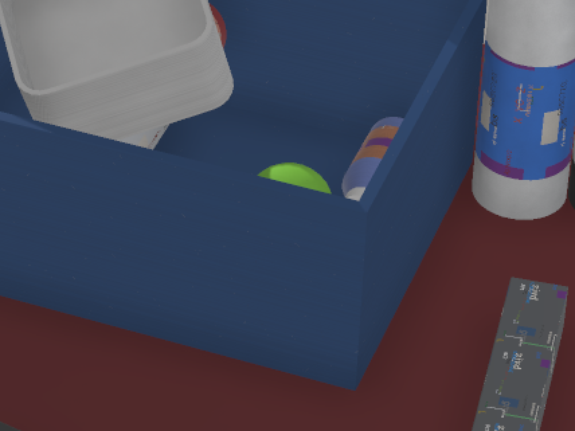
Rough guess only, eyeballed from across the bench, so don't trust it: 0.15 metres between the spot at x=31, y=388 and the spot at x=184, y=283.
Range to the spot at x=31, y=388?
2.25 metres
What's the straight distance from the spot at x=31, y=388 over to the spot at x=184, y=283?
0.14 metres
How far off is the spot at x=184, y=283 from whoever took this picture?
2.26 metres
